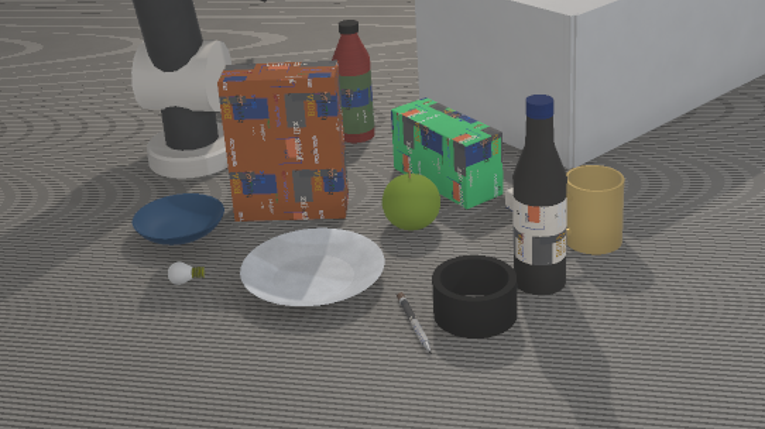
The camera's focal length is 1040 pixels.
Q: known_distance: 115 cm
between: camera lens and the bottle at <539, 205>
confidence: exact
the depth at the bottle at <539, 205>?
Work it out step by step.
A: Depth = 115.0 cm (your figure)
Answer: 115.0 cm
